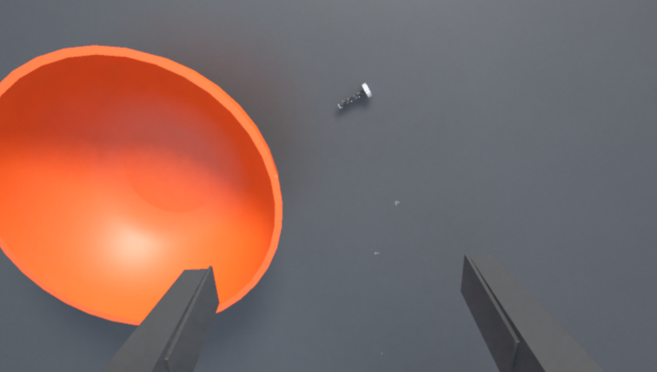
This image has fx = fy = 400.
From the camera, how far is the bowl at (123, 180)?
About 21.5 centimetres
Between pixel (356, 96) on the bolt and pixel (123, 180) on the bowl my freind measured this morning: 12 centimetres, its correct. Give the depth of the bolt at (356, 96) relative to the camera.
About 18.1 centimetres
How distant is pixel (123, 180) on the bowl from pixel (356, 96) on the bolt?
12 centimetres
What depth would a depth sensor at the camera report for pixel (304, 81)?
About 18.3 centimetres
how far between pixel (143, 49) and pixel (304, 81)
About 7.2 centimetres
